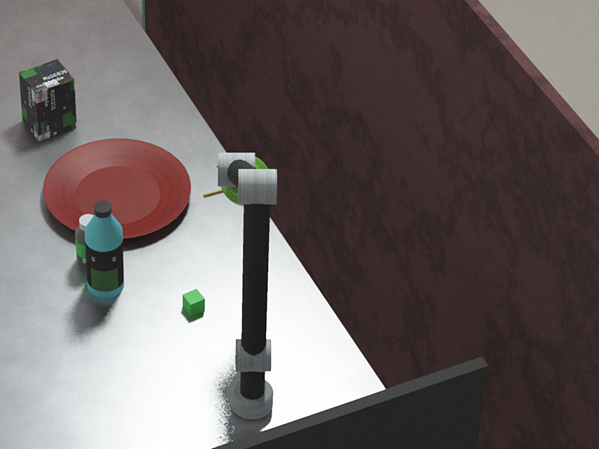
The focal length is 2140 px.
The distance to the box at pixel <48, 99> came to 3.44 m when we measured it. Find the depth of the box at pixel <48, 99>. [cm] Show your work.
Depth = 344.0 cm (from the question)
No estimate is needed, so the answer is 344.0 cm.
